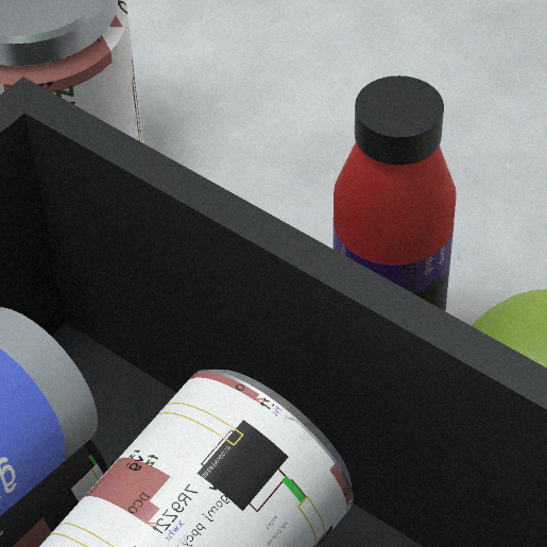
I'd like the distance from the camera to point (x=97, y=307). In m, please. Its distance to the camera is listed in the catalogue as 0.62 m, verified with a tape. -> 0.62
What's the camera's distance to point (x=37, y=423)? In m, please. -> 0.487
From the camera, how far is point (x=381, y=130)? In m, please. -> 0.526
